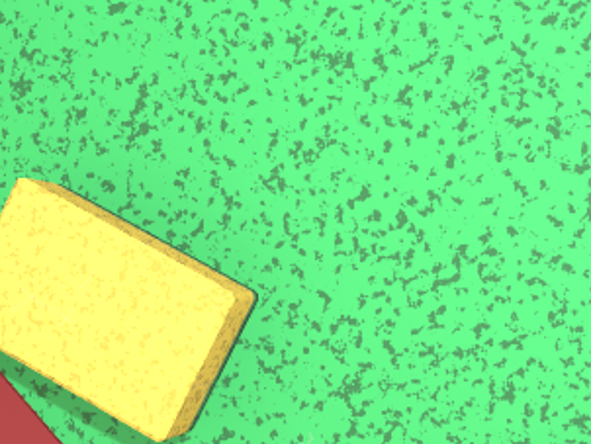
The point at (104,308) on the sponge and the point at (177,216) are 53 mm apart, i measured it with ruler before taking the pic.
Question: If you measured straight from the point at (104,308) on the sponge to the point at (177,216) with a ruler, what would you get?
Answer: It comes to 53 mm.

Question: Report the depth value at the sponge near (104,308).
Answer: The depth is 450 mm.

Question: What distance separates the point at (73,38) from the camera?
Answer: That's 497 mm.

